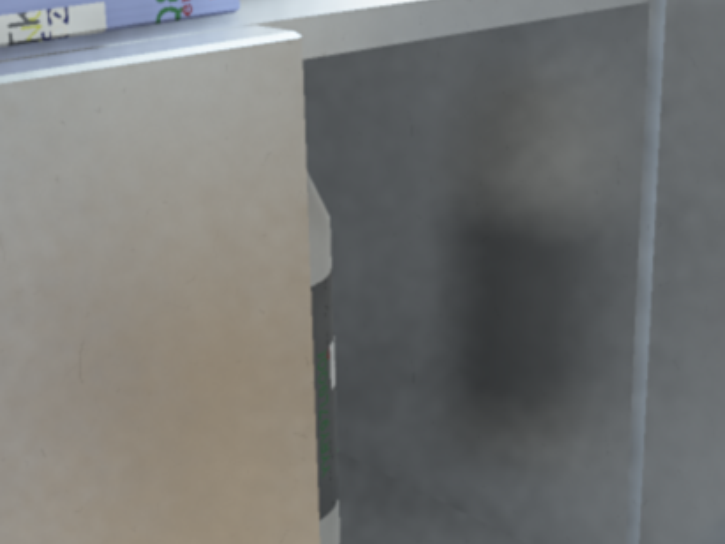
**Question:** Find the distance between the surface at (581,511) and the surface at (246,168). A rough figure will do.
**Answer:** Somewhere around 19 cm.

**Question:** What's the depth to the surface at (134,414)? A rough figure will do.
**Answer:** Its depth is about 26 cm.

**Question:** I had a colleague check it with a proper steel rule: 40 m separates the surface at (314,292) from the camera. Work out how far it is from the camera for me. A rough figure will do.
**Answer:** That 40 m doesn't fit this picture. I'd estimate 40 cm.

